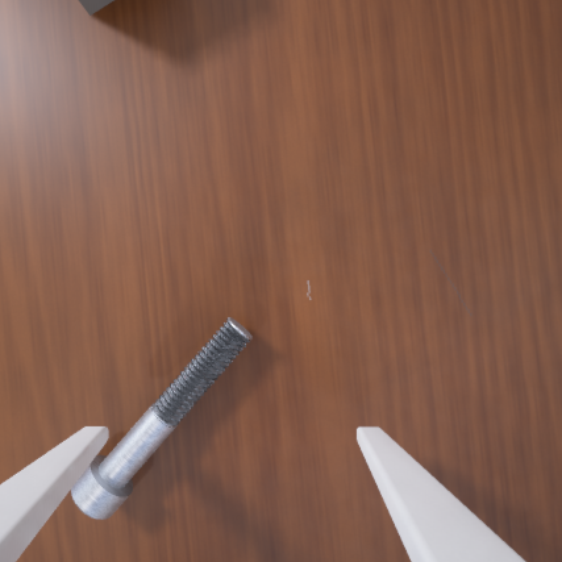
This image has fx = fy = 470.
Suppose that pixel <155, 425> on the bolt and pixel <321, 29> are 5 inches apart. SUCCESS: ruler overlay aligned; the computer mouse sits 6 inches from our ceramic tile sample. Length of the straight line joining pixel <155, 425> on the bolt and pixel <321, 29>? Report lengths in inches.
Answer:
5
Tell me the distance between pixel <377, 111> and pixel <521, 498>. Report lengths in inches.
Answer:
5
